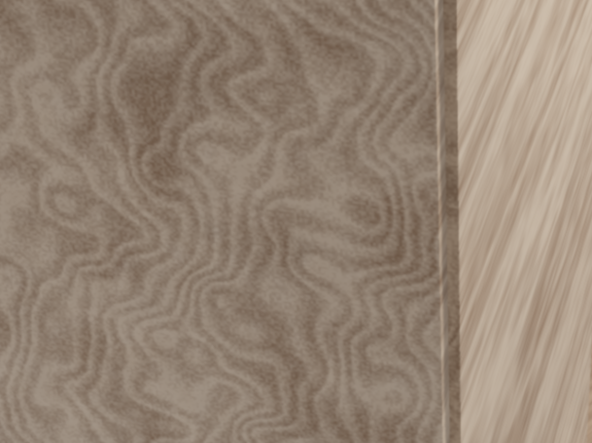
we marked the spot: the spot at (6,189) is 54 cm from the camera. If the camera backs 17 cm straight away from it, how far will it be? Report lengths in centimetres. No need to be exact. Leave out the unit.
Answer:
71
